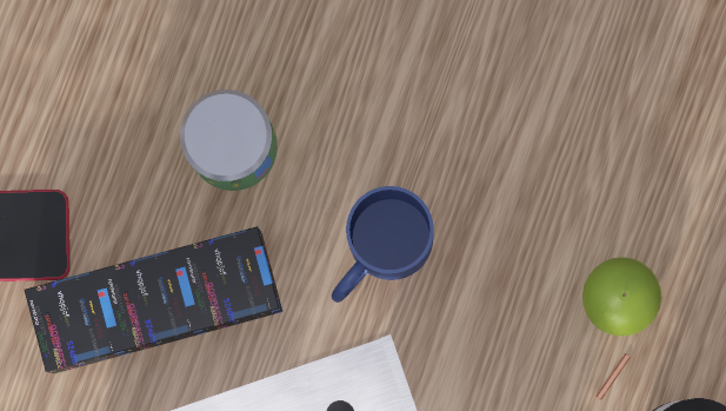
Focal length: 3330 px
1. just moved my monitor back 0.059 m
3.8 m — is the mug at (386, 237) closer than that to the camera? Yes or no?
Yes.
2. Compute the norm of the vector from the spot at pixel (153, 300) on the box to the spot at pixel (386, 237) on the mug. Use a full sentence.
In the real scene, the spot at pixel (153, 300) on the box and the spot at pixel (386, 237) on the mug are separated by 0.2 m, point to point.
